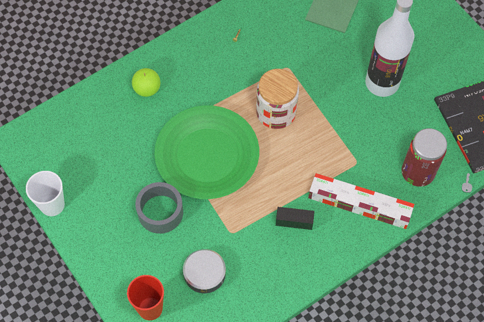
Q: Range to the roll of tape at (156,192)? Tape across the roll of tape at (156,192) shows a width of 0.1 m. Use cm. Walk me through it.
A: True size ≈ 10.0 cm (as stated)
Opposite edges: (137, 213), (182, 202)
Size in pixels = √((182 − 137)² + (213 − 202)²) = 46 px
Focal length ≈ 930 px
Depth = focal length × true size / size in pixels = 930 × 10.0 / 46 = 202.2 cm
